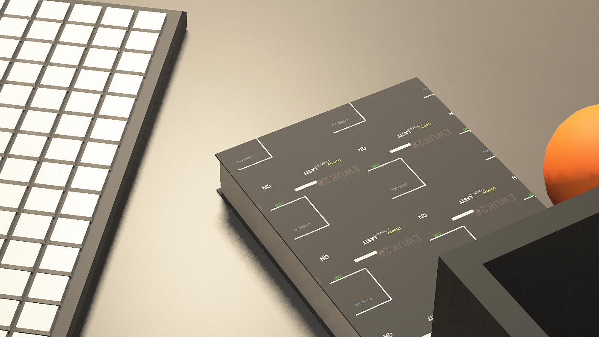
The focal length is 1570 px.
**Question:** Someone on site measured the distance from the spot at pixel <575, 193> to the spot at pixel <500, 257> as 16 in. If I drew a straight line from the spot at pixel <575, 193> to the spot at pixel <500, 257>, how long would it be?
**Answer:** 16 in

